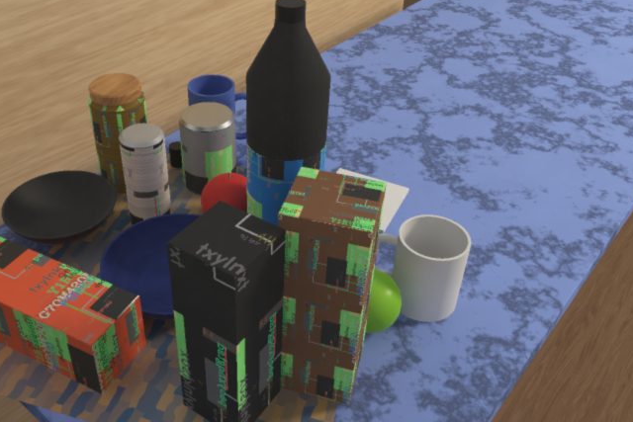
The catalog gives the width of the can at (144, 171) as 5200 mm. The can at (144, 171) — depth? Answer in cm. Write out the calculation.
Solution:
5200 mm can't be right, so I'll go by the picture.
True size: about 4.9 cm
Edges: (125, 175), (166, 169)
Apparent size = sqrt((166 - 125)^2 + (175 - 169)^2) = 41 px
Focal length: about 660 px
Depth = focal length * true size / apparent size = 660 * 4.9 / 41 = 78.9 cm
